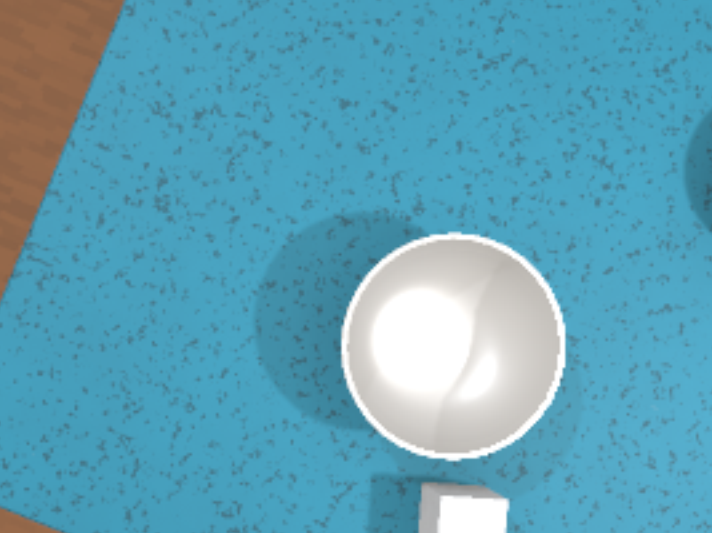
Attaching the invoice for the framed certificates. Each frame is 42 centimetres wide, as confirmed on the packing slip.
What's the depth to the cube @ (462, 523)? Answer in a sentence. It's about 41.3 centimetres away.
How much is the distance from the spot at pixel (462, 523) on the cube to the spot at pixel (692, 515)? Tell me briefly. Somewhere around 15.9 centimetres.
